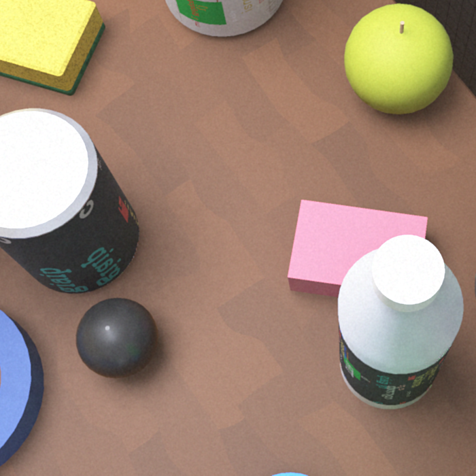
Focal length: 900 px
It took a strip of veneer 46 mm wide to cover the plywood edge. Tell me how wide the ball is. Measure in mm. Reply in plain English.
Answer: Somewhere near 45 mm.
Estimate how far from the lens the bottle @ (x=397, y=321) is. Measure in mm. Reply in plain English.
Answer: Its depth is about 393 mm.
